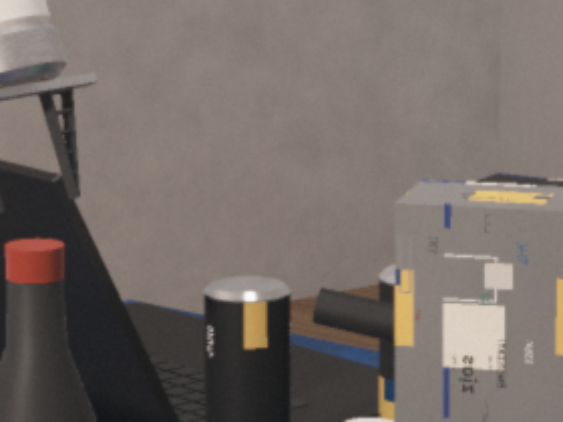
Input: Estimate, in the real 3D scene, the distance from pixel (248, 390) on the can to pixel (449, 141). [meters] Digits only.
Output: 3.57
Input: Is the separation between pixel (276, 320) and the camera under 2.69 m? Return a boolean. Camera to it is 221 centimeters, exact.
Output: True
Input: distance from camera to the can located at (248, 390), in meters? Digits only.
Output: 2.21
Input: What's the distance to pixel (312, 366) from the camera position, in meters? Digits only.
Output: 2.53
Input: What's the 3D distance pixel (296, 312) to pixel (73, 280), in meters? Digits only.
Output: 3.41
